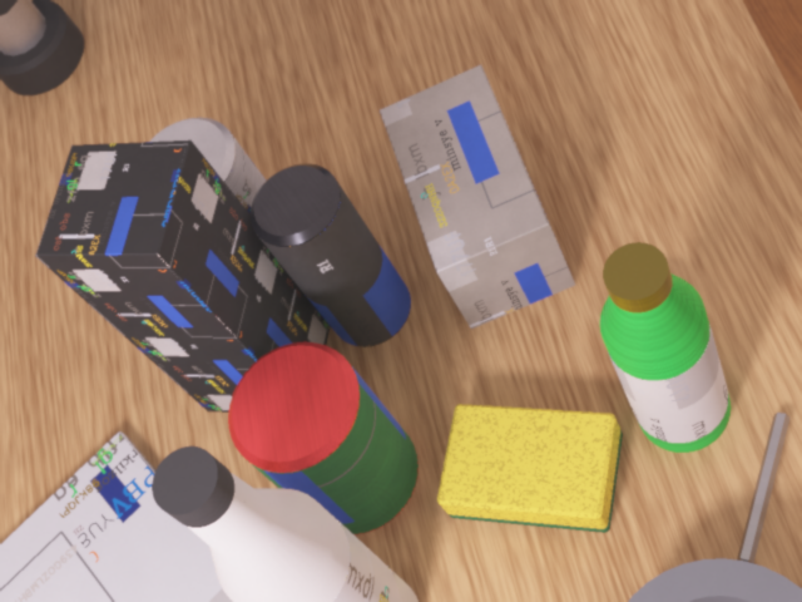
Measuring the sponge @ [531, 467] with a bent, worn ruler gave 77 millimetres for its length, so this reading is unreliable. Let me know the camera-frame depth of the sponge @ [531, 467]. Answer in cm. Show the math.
Actual size ≈ 9.5 cm
Edge pixels: (445, 457), (617, 474)
Size in the image = sqrt((617 - 445)^2 + (474 - 457)^2) = 173 px
Focal length ≈ 1330 px
Distance = focal length * actual size / size in the image = 1330 * 9.5 / 173 = 73.0 cm
